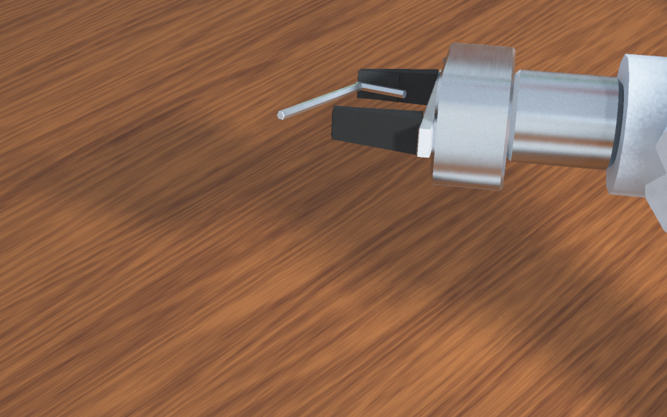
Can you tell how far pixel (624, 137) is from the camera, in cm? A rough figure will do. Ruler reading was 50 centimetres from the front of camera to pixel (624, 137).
I'll go with the given 50 centimetres.
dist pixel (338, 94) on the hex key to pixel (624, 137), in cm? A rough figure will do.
Straight line: 16 centimetres.
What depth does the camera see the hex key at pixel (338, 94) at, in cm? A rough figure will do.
It's 57 centimetres away.
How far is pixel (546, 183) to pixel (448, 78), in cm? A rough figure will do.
It comes to 40 centimetres.
